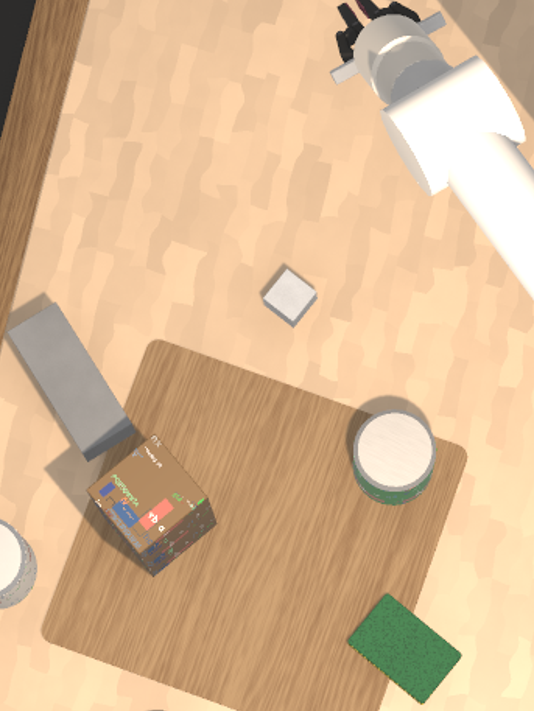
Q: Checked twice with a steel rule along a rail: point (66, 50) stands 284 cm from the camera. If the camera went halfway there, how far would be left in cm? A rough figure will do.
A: 142
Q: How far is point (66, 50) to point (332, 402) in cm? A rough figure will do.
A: 78
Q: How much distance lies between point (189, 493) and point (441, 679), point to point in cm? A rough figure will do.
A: 24
